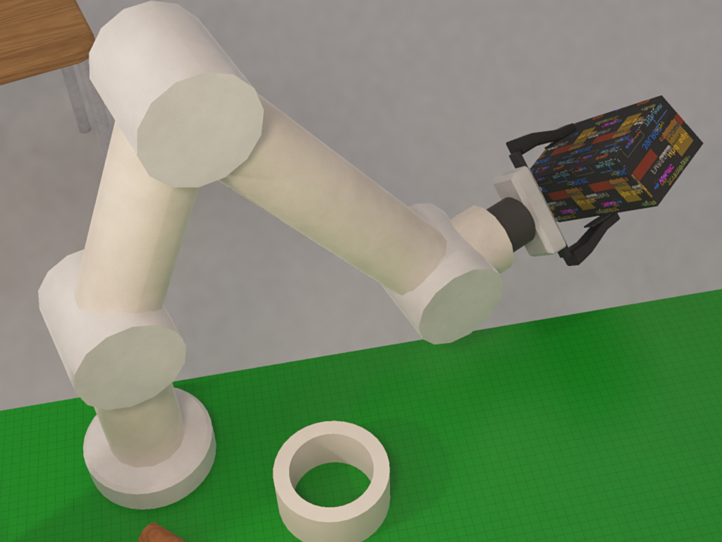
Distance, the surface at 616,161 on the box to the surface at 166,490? 51.3 cm
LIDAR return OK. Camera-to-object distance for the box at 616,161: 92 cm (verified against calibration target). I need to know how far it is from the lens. 92 cm
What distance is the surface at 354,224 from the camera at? 80.2 cm
